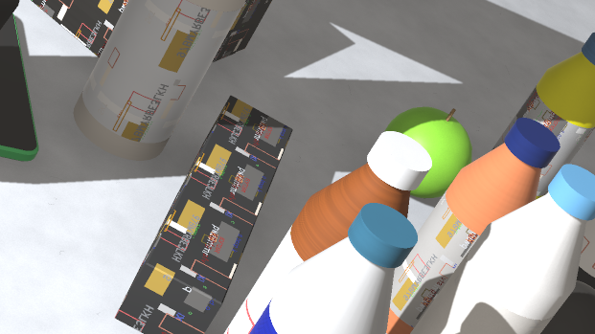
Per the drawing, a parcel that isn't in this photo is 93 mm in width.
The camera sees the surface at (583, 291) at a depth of 973 mm.
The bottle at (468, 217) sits 907 mm from the camera.
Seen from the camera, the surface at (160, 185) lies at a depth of 966 mm.
